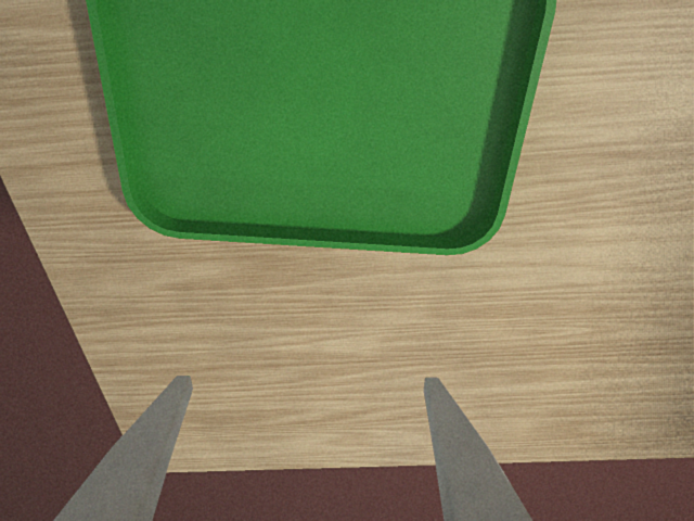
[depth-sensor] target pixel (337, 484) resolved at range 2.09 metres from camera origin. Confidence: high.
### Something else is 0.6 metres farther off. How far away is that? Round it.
That would be 2.69 metres.

